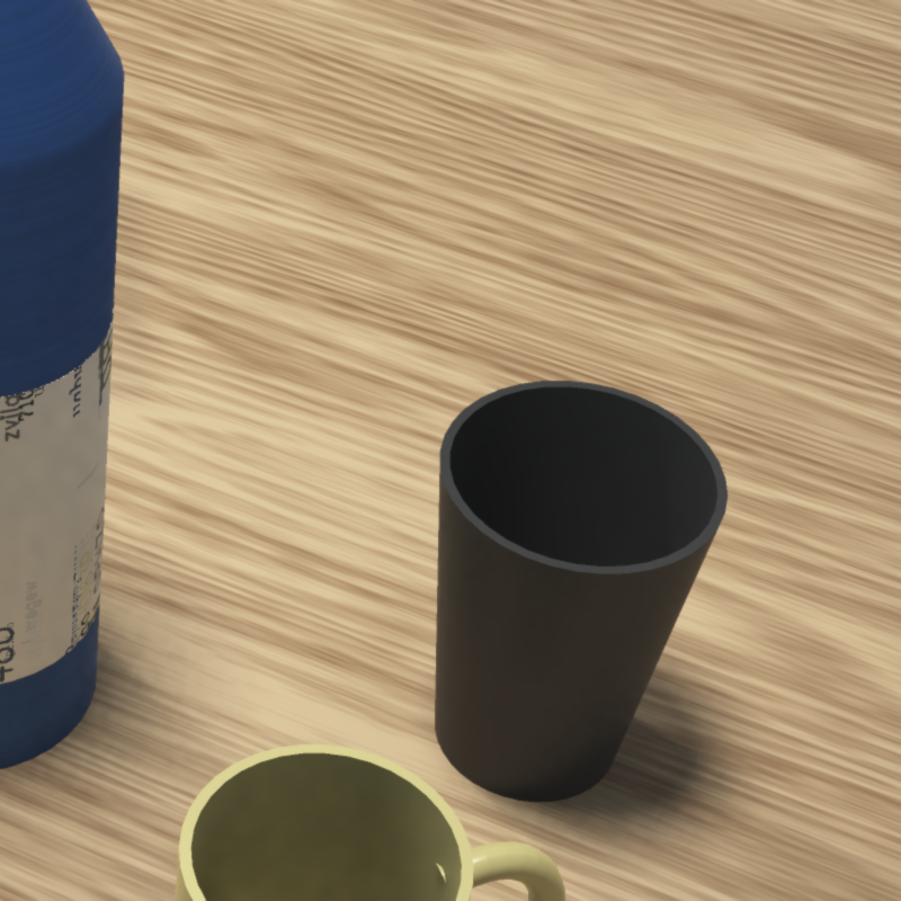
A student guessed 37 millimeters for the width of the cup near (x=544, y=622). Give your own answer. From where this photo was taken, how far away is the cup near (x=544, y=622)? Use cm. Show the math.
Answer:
True span: about 7.5 cm
Endpoints: (437, 589), (688, 594)
Span in pixels = sqrt((688 - 437)^2 + (594 - 589)^2) = 251 px
Focal length: about 2410 px
Distance from the camera = focal length * true span / span in pixels = 2410 * 7.5 / 251 = 72.0 cm
